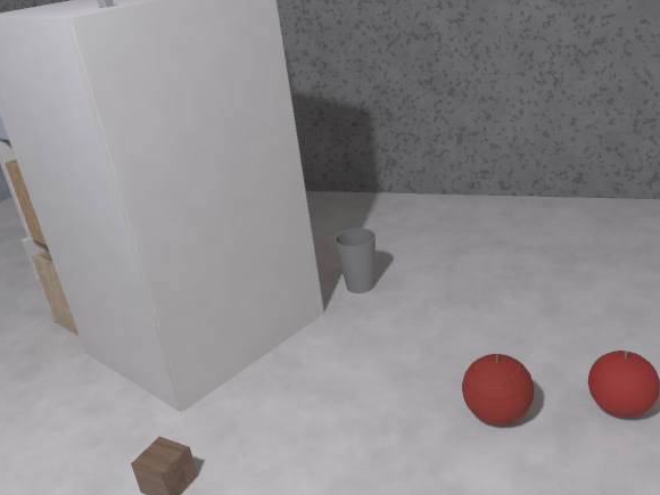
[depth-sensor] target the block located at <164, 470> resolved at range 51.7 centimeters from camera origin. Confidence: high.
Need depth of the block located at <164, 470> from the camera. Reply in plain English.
The distance from the camera to the block located at <164, 470> is 51.7 centimeters.
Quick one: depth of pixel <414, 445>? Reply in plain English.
The camera sees pixel <414, 445> at a depth of 55.2 centimeters.
